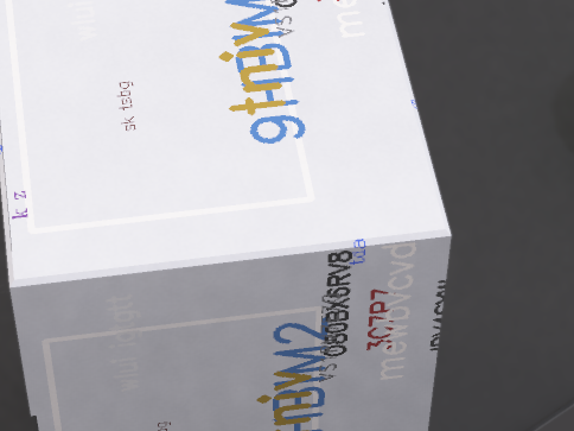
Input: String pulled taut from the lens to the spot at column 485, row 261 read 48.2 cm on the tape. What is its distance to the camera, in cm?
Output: That's 48.2 cm.
